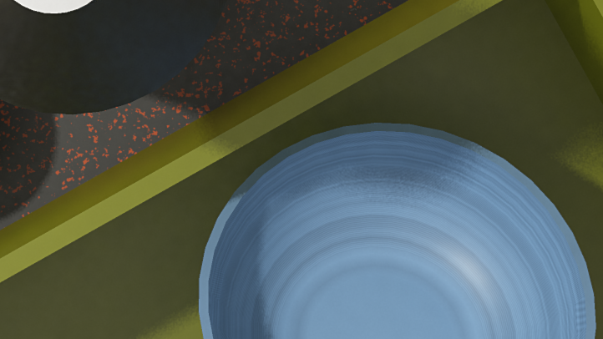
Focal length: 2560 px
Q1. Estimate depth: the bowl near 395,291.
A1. 86.1cm

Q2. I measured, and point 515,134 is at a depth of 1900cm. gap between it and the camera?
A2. I think there's been a mix-up: it looks like 91.1cm, not 1900cm.

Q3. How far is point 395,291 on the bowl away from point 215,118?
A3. 8.4cm

